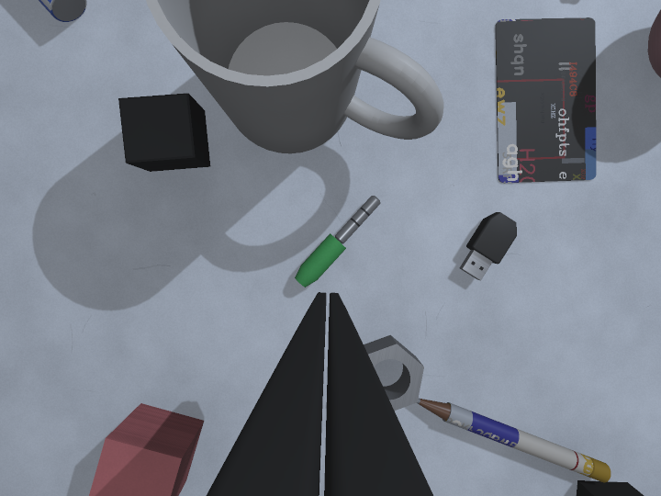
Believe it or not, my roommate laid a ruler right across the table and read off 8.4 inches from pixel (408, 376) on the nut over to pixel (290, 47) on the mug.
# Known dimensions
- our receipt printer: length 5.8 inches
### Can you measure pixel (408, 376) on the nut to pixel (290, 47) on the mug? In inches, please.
8.4 inches

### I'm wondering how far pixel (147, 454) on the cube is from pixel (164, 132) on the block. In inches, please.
6.8 inches

